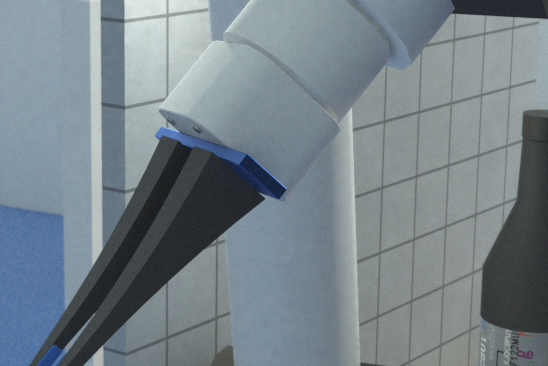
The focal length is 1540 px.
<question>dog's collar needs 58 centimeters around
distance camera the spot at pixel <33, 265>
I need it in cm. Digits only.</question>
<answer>492.4</answer>
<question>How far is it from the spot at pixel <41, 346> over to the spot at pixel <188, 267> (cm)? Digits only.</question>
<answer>318.5</answer>
